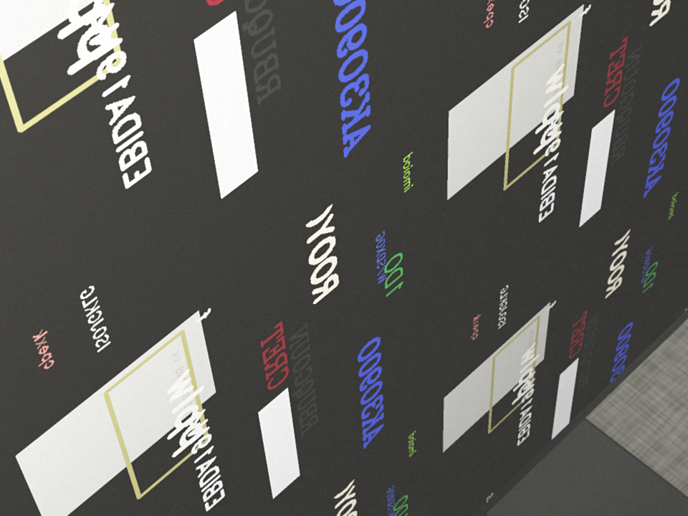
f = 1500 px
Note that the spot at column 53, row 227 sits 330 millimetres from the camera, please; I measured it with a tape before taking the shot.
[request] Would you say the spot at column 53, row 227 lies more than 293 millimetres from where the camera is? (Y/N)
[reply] Y
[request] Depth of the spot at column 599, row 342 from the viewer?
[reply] 655 millimetres
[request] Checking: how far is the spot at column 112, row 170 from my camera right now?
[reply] 334 millimetres
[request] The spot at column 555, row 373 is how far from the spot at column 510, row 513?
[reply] 154 millimetres
